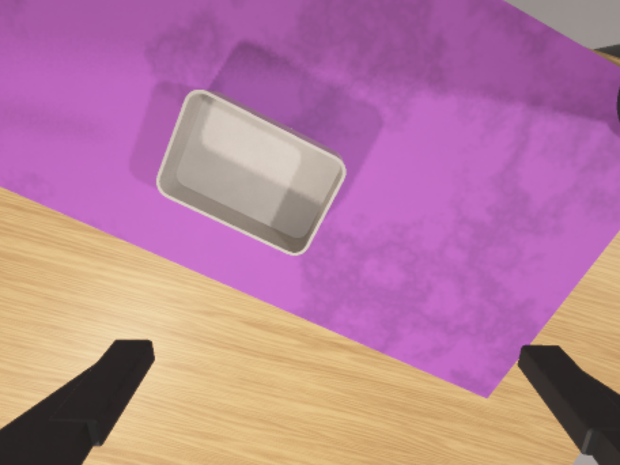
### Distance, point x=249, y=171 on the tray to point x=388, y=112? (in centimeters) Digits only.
13

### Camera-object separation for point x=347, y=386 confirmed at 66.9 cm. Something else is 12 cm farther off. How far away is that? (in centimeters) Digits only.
78.9

